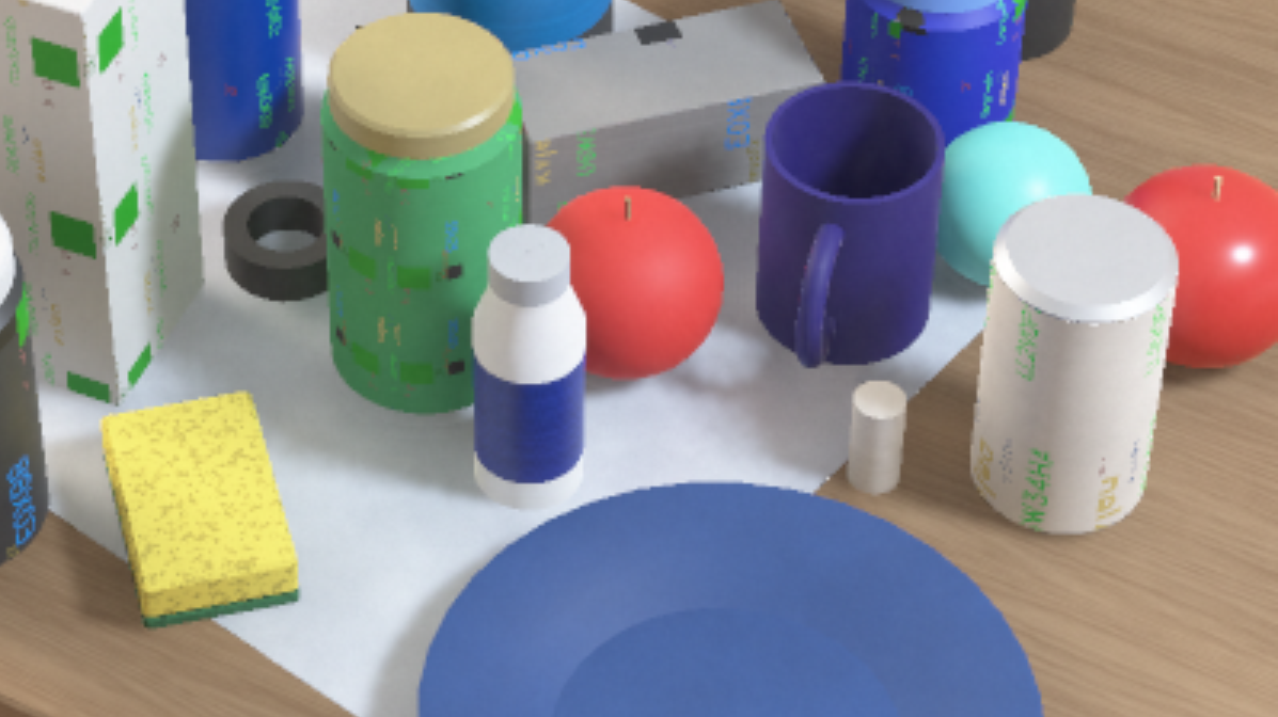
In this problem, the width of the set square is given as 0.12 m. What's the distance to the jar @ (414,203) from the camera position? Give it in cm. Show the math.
Physical size ≈ 7.4 cm
Edge pixels: (325, 212), (520, 212)
Size in pixels = 520 - 325 = 195 px
Focal length ≈ 3970 px
Depth = focal length · physical size / size in pixels = 3970 · 7.4 / 195 = 150.7 cm
